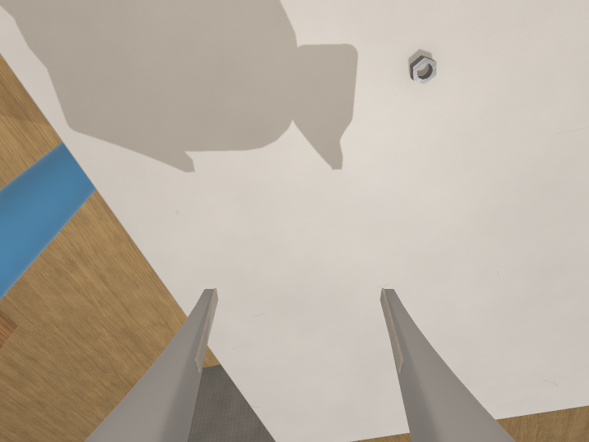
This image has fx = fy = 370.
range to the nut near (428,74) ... 15.7 cm
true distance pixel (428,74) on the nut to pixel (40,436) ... 213.1 cm
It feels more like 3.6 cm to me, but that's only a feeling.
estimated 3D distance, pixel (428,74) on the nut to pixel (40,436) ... 213.1 cm
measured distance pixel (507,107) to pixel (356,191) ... 7.9 cm
